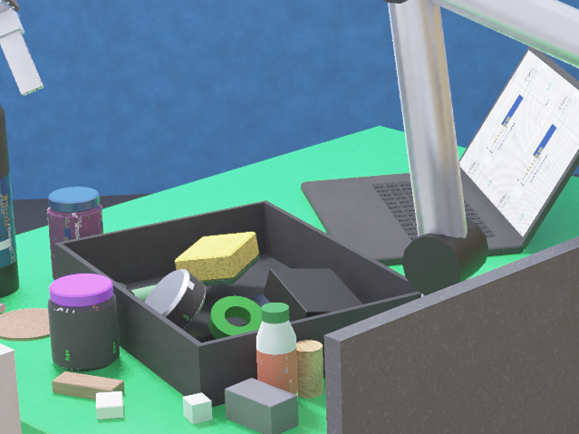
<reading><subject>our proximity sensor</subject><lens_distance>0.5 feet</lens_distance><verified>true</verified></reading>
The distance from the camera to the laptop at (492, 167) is 9 feet.
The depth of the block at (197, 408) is 6.9 feet.
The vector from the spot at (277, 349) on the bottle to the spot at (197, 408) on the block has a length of 0.3 feet.
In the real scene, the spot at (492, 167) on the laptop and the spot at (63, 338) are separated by 2.6 feet, point to point.
